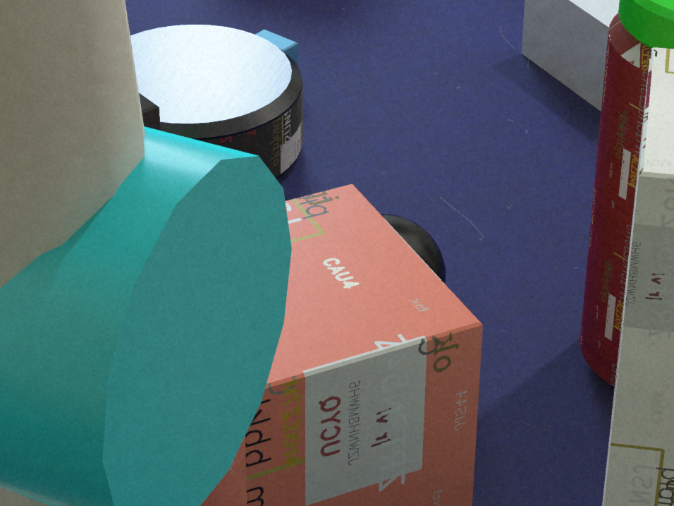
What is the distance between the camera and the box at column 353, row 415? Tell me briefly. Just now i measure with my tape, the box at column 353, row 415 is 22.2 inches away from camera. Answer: The camera is 22.2 inches from the box at column 353, row 415.
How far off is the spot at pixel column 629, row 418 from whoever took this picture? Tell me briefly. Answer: Depth: 19.8 inches.
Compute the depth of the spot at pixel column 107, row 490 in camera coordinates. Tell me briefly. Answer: 15.5 inches from the camera.
